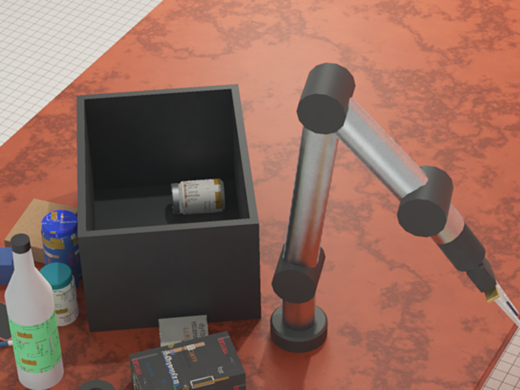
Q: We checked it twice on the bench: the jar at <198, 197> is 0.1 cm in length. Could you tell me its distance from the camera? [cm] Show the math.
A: 0.1 cm can't be right, so I'll go by the picture.
Actual size ≈ 9.6 cm
Opposite edges: (172, 198), (223, 195)
Apparent size = √((223 - 172)² + (198 - 195)²) = 51 px
Focal length ≈ 1530 px
Depth = focal length × actual size / apparent size = 1530 × 9.6 / 51 = 288.0 cm
